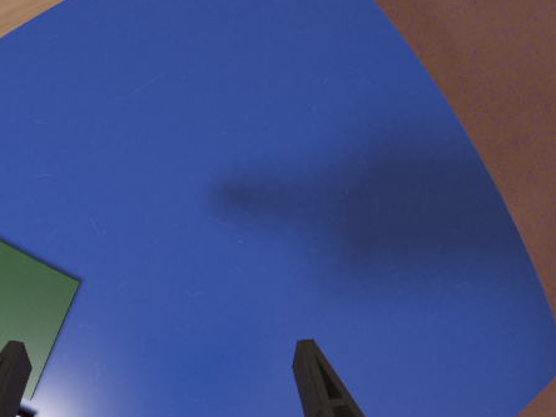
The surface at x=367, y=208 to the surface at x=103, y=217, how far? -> About 16.4 cm
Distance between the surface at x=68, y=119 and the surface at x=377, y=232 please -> About 21 cm
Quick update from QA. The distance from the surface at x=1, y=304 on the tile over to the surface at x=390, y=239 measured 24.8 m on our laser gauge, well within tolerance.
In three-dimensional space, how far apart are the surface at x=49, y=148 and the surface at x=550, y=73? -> About 146 cm
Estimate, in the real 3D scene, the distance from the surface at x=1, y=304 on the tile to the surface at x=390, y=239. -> About 24.8 cm, going by the photo. Is 24.8 m a typo?
